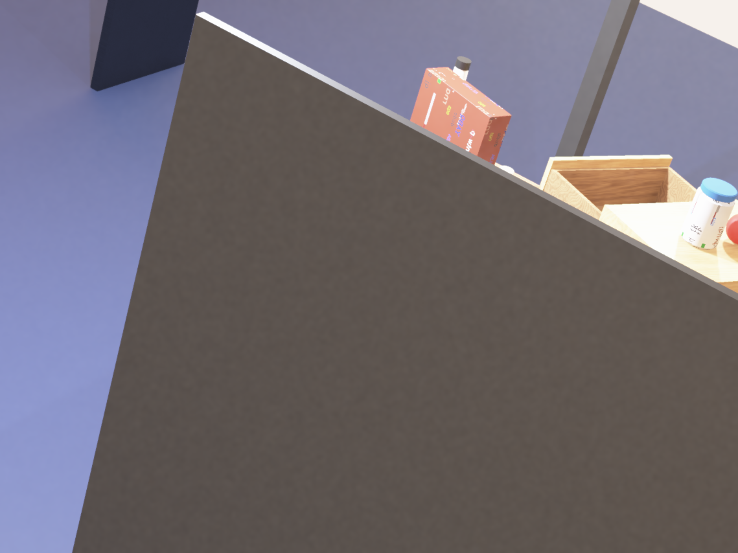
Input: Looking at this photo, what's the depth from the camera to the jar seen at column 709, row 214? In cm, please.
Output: 302 cm
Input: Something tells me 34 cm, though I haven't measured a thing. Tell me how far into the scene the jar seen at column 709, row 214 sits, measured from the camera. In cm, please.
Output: 302 cm
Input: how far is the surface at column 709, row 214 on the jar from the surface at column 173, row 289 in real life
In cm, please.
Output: 96 cm
